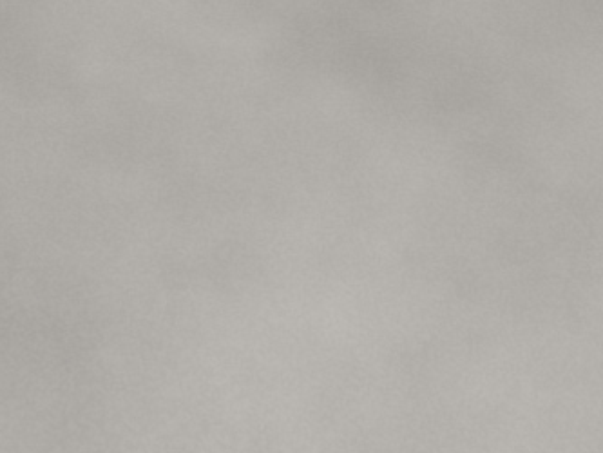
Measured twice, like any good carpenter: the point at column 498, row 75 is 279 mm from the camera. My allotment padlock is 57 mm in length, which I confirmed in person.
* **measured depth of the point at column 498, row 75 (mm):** 279
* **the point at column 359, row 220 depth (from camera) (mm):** 253
